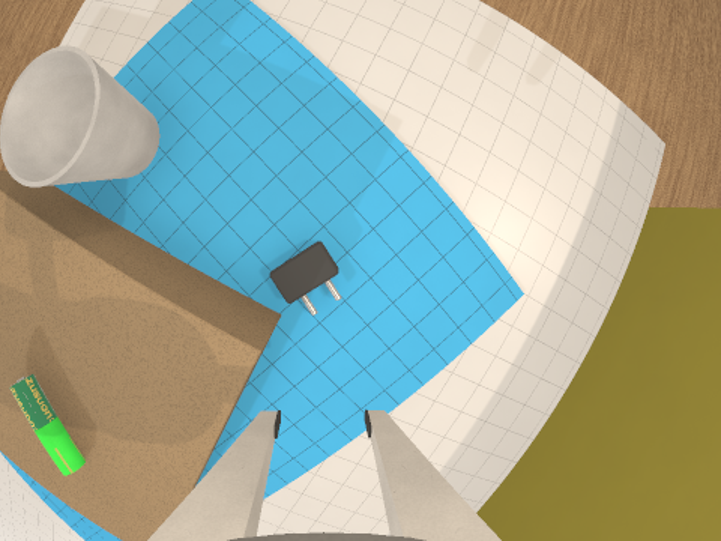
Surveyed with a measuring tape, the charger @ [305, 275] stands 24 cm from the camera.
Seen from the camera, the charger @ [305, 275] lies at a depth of 24 cm.
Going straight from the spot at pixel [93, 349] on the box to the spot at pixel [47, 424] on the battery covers 7 cm.
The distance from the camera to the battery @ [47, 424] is 17 cm.
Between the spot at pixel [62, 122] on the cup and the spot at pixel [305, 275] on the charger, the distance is 21 cm.
